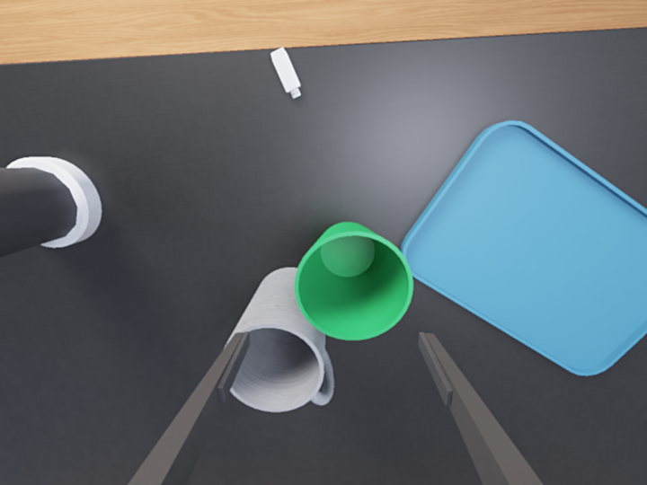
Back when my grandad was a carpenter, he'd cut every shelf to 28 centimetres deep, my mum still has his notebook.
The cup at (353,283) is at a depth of 31 centimetres.
